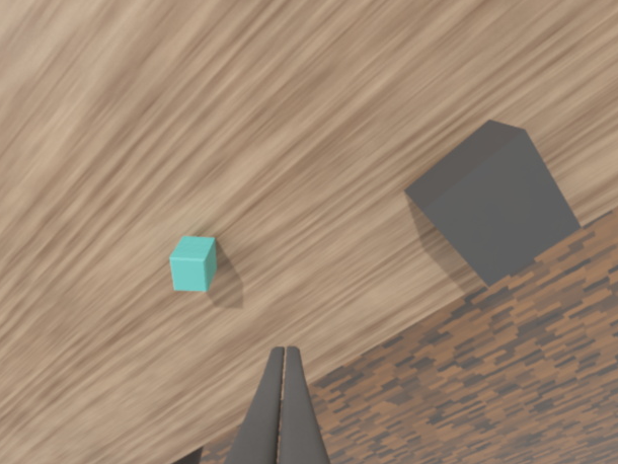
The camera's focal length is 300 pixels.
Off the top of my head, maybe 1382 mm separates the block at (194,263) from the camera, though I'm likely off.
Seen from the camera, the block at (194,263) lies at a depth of 186 mm.
